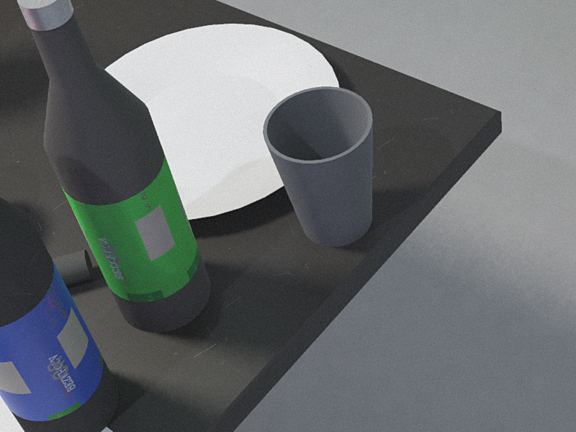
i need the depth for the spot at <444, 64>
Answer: I'd say 2314 mm.
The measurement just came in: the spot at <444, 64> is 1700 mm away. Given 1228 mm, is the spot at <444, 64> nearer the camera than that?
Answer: No.
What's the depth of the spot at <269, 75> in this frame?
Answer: 757 mm.
